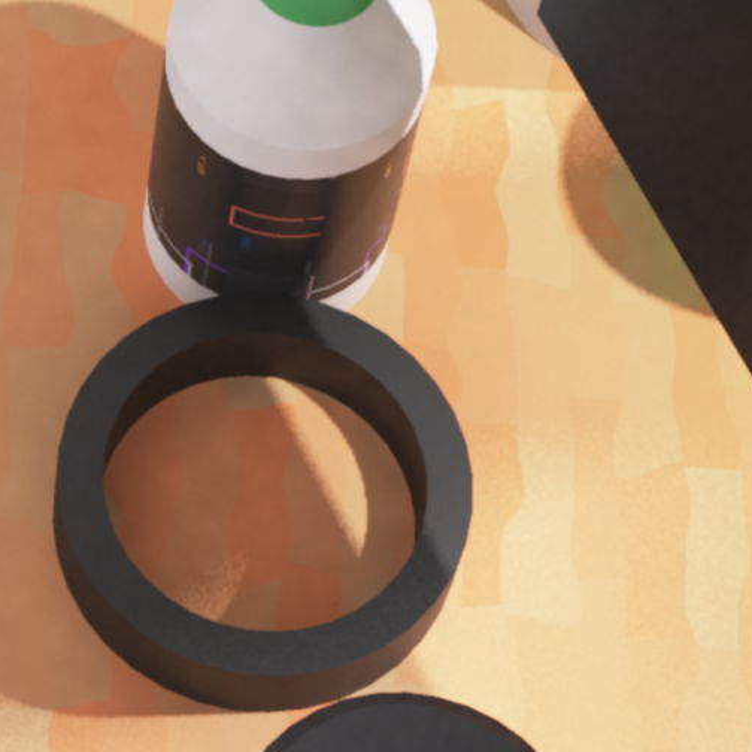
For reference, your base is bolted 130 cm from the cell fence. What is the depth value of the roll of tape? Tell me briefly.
91.4 cm.
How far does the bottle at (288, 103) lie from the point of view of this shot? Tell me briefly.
84.6 cm, roughly.
